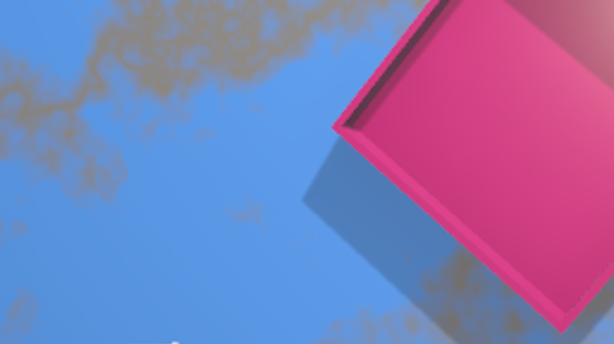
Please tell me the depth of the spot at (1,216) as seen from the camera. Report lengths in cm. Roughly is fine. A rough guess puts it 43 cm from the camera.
~55 cm

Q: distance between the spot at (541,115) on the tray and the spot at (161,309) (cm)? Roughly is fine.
~21 cm

